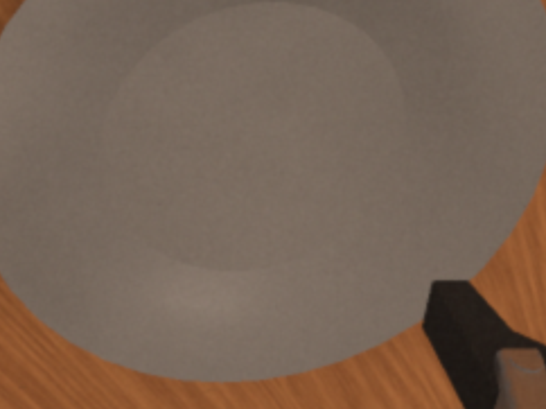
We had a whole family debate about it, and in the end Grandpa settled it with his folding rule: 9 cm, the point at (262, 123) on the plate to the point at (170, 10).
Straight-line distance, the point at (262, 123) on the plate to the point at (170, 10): 9 cm.
